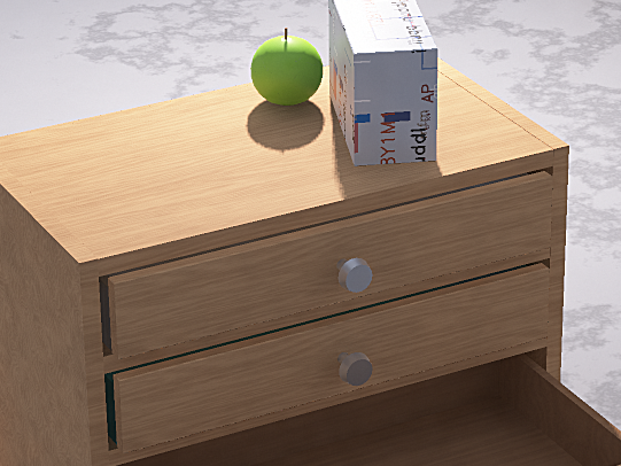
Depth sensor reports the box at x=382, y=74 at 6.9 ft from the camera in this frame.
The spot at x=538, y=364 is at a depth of 7.4 ft.
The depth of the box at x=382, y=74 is 6.9 ft.
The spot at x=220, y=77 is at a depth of 10.6 ft.
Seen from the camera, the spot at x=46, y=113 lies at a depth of 10.3 ft.
